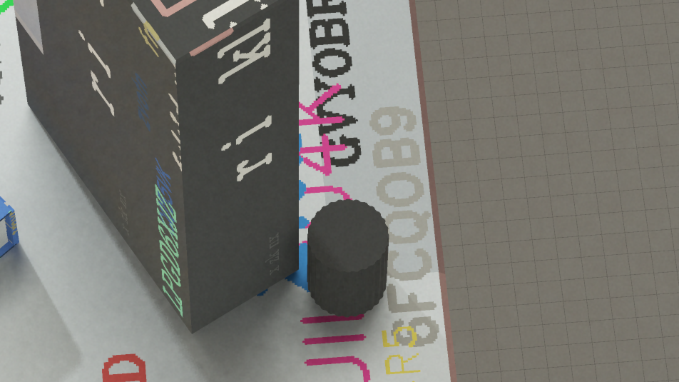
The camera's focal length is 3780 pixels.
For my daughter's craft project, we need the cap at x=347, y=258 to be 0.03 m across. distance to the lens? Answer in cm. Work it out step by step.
Actual size ≈ 2.2 cm
Endpoints: (307, 257), (387, 257)
Size in pixels = 387 − 307 = 80 px
Distance = focal length × actual size / size in pixels = 3780 × 2.2 / 80 = 104.0 cm
